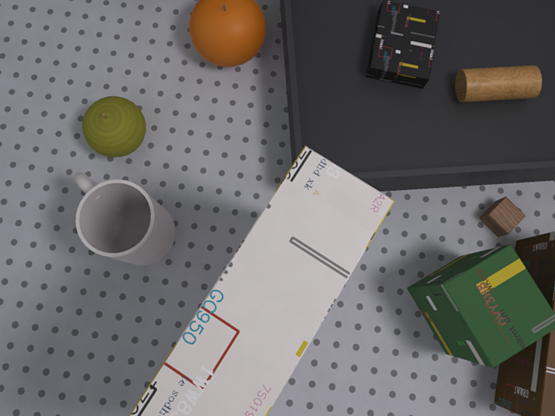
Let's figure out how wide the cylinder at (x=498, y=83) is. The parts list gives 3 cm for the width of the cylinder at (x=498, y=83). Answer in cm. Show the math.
True size = 3.0 cm (as stated)
Answer: 3.0 cm
